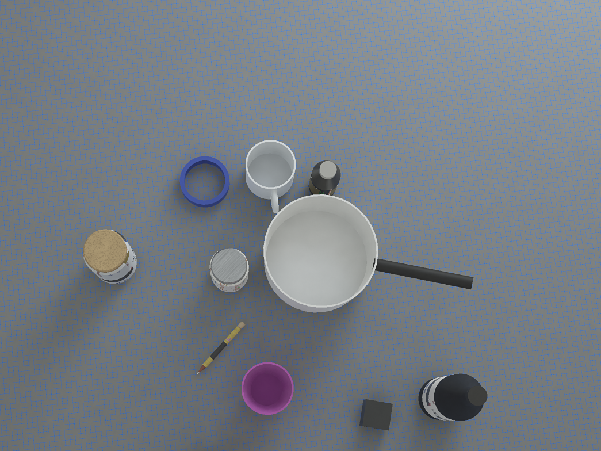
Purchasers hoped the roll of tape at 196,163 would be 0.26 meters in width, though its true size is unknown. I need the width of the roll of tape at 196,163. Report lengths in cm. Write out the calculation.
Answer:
Depth ≈ 183.8 cm
Edges: (180, 181), (229, 181)
Span in pixels = 229 − 180 = 49 px
Focal length ≈ 990 px
Actual span = depth × span in pixels / focal length = 183.8 × 49 / 990 = 9.1 cm
